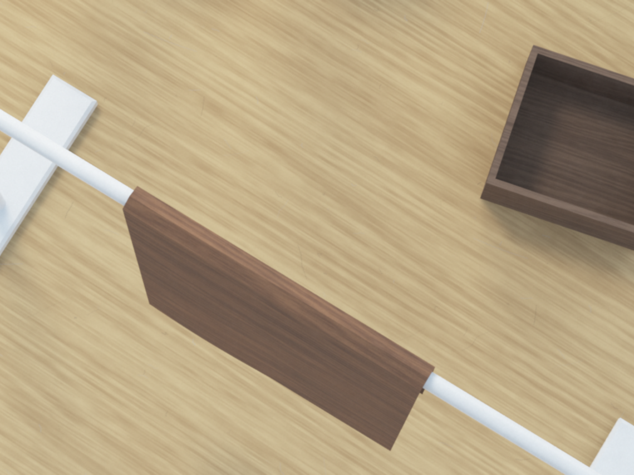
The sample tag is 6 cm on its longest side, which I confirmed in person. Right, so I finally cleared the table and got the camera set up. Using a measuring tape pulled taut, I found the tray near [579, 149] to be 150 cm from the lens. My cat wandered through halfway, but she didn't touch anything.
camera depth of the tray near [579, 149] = 150 cm
